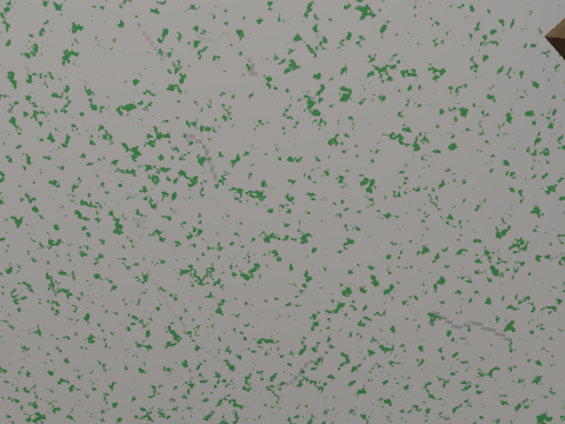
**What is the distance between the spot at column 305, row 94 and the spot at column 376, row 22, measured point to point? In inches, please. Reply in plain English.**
Taking depth into account, the spot at column 305, row 94 and the spot at column 376, row 22 are 0.5in apart.

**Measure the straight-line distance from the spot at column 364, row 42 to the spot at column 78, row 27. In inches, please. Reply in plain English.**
A string stretched from the spot at column 364, row 42 to the spot at column 78, row 27 would measure 1.6in.

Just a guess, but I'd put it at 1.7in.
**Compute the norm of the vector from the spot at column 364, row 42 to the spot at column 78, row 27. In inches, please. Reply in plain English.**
Taking depth into account, the spot at column 364, row 42 and the spot at column 78, row 27 are 1.6in apart.

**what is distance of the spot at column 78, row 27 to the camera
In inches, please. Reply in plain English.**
The spot at column 78, row 27 is at a depth of 3.1in.

